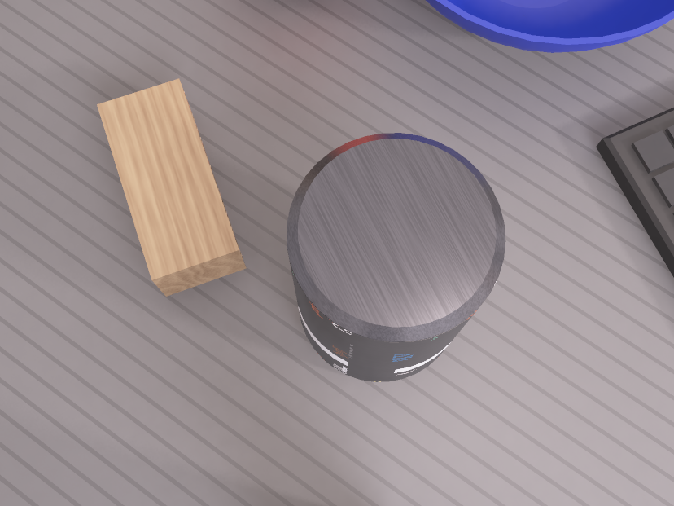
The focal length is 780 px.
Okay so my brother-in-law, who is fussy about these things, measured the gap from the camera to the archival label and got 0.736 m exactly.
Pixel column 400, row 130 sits 0.388 m from the camera.
